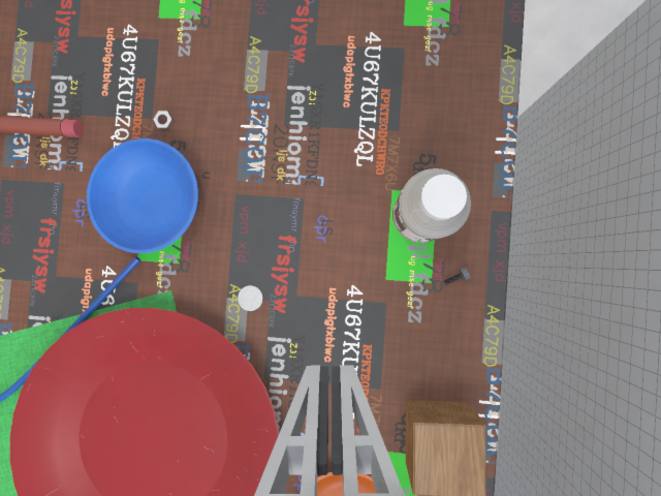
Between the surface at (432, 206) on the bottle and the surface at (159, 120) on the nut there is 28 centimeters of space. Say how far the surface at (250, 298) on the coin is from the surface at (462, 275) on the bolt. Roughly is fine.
Approx. 20 centimeters.
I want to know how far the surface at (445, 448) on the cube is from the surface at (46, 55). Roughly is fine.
Approx. 52 centimeters.
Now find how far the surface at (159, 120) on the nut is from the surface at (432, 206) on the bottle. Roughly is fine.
28 centimeters.
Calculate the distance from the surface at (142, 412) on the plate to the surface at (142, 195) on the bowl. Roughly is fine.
Approx. 21 centimeters.
